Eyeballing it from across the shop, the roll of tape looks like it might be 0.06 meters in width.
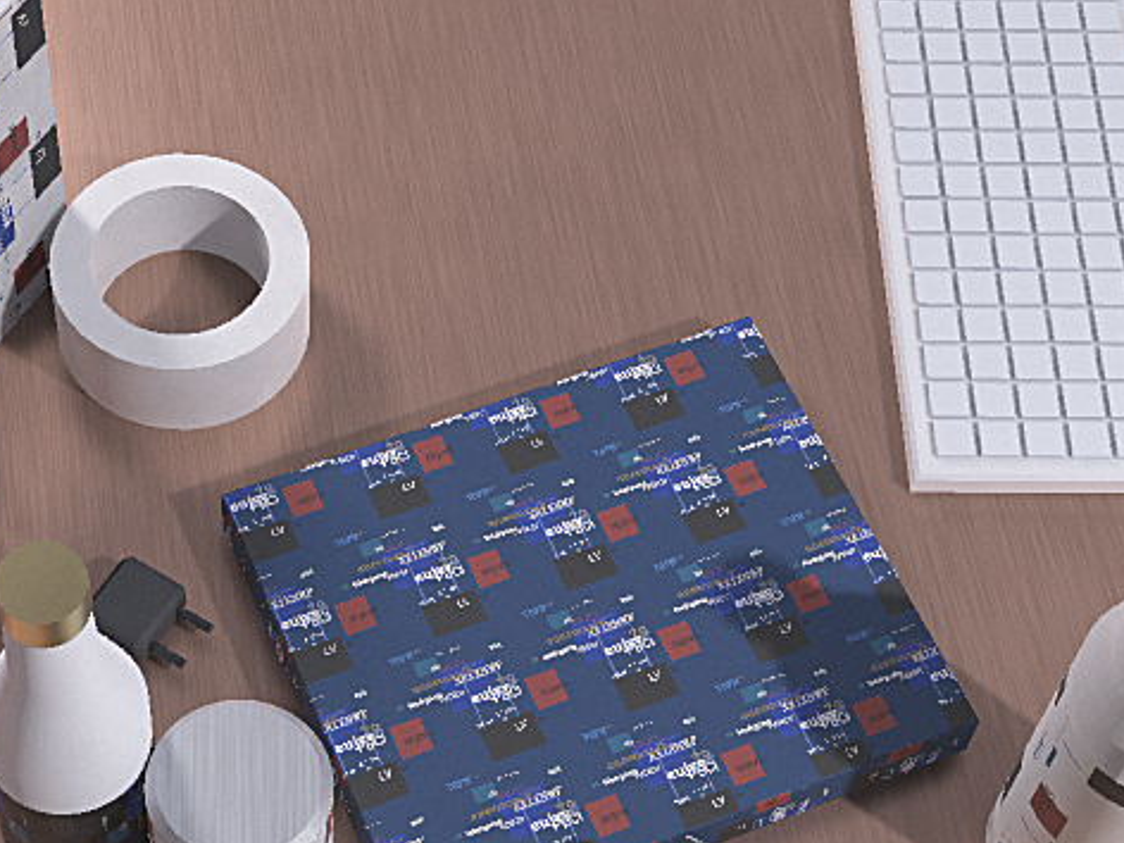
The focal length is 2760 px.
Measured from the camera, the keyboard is 1.24 meters away.
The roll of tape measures 0.11 meters across.
